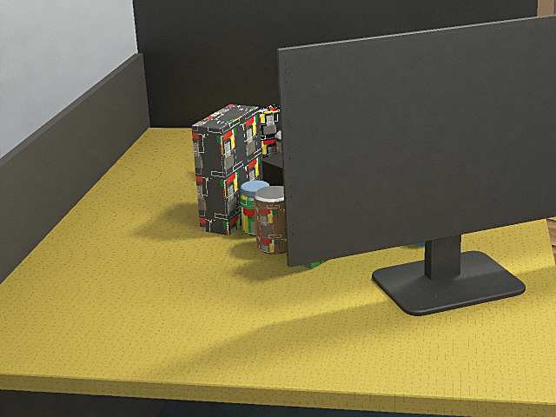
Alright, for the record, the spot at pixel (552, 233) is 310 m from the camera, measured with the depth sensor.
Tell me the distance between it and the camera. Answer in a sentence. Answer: That 310 m doesn't fit this picture. I'd estimate 314 cm.
